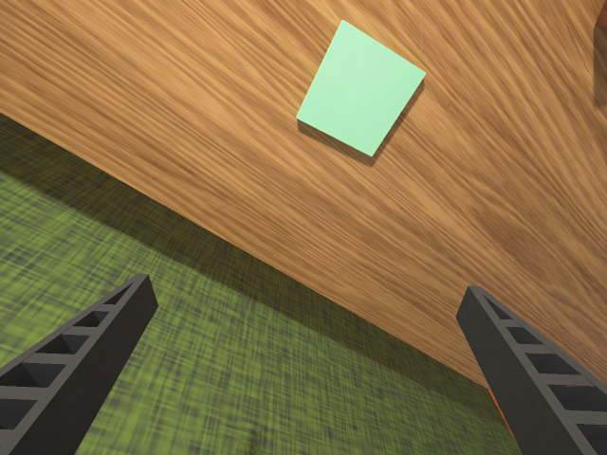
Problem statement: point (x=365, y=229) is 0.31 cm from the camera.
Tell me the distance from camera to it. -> That 0.31 cm doesn't fit this picture. I'd estimate 0.307 metres.
